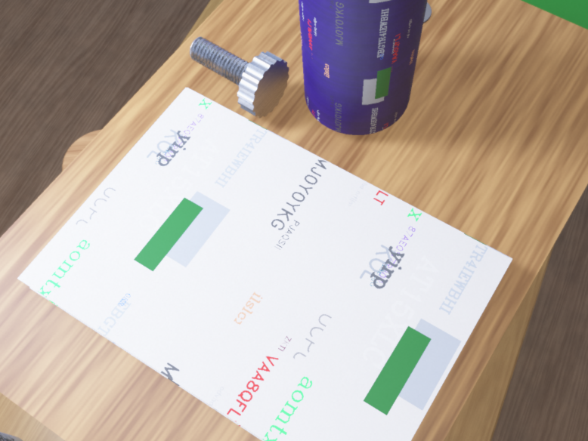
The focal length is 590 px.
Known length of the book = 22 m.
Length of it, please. About 22.5 cm, going by the photo. Is 22 m a typo?
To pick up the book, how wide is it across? 15.5 cm
